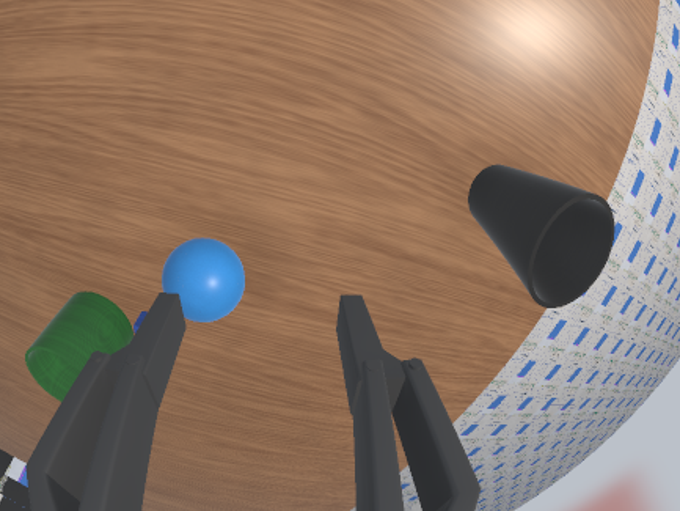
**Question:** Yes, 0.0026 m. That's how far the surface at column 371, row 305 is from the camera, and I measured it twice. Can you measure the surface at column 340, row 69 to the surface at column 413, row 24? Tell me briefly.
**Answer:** Estimated: 0.058 m.

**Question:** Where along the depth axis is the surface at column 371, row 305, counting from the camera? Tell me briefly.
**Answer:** It looks closer to 0.267 m, so I'd double-check that 0.0026 m.

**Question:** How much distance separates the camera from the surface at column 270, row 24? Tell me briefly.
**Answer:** Close to 0.163 m.

